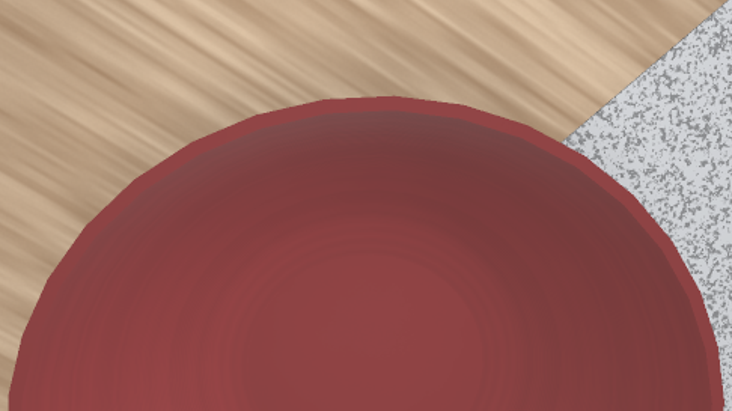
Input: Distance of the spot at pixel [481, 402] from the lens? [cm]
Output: ~20.4 cm
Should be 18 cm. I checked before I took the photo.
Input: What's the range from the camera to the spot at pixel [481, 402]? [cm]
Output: 18 cm
